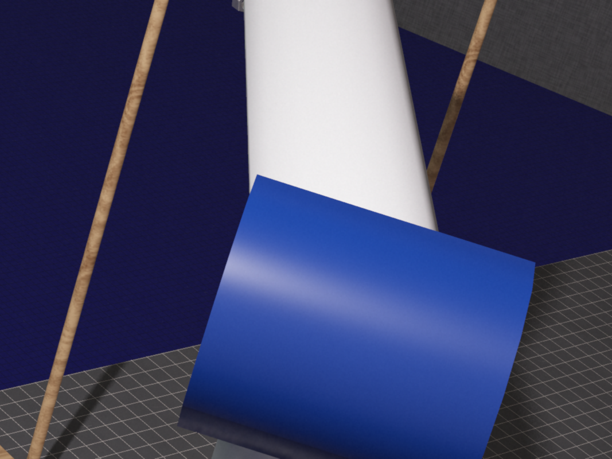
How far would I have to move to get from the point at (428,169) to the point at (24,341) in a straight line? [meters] ~1.696 m.
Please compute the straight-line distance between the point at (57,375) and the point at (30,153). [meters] ~2.3 m.
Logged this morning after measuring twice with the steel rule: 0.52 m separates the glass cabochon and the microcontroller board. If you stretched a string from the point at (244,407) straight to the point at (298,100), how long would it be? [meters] ~0.189 m.
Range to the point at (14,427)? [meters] ~1.823 m.
